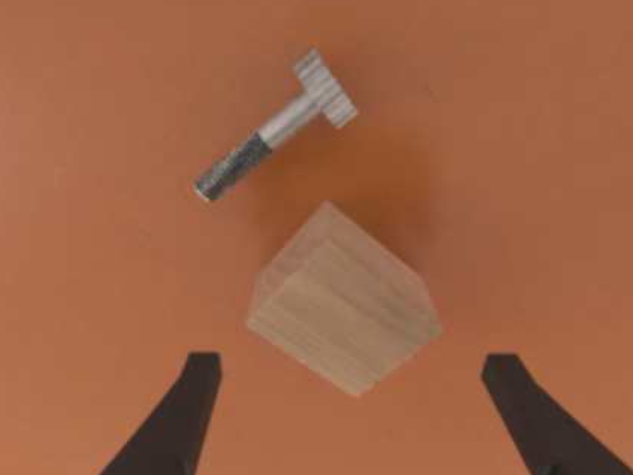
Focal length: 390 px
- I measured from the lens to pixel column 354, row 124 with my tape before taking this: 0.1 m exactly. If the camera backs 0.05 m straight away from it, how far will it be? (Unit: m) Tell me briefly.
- That comes to 0.15 m.
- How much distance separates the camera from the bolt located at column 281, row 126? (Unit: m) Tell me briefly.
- That's 0.089 m.
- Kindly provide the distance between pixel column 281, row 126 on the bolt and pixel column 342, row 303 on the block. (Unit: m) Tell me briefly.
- Straight line: 0.043 m.
